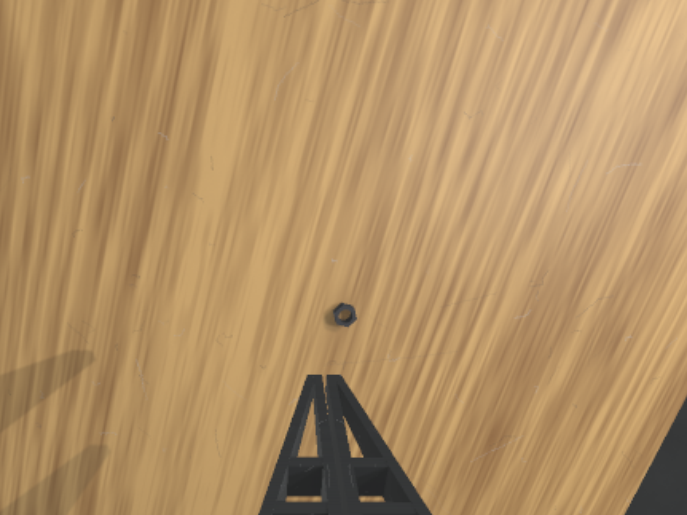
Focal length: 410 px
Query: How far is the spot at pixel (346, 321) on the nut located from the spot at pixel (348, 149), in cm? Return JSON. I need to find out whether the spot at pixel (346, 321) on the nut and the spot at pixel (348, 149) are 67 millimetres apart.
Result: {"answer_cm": 7.7}
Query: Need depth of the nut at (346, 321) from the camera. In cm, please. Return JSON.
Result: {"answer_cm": 19}
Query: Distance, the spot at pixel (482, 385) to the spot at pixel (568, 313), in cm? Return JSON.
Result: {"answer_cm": 5.3}
